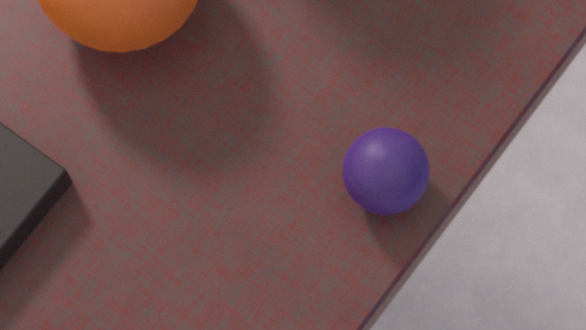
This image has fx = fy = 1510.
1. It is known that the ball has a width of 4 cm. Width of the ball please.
4 cm
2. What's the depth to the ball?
70 cm
